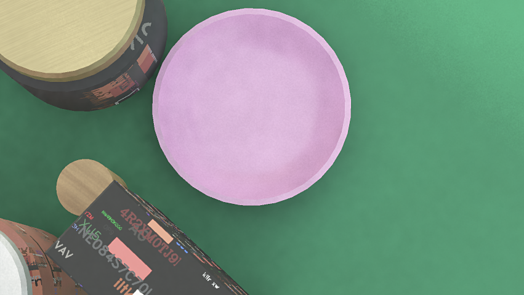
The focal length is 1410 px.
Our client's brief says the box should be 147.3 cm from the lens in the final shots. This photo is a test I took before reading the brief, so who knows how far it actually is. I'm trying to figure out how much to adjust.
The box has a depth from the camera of 53.9 cm.
